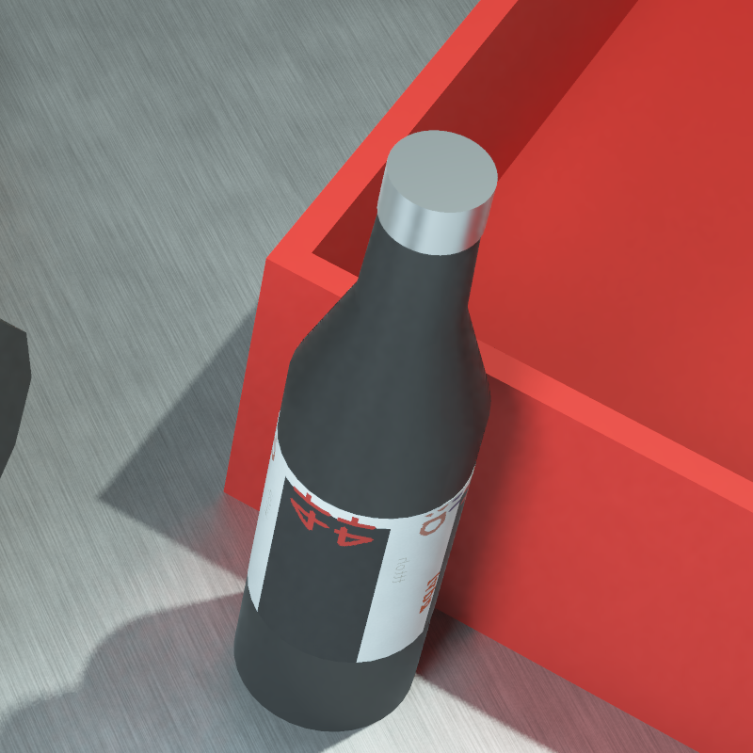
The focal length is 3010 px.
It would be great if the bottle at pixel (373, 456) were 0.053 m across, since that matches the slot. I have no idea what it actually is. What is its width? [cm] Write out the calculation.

Distance ≈ 87.0 cm
Edge pixels: (280, 410), (478, 451)
Apparent size = √((478 − 280)² + (451 − 410)²) = 202 px
Actual size = distance × apparent size ÷ focal length = 87.0 × 202 ÷ 3010 = 5.8 cm
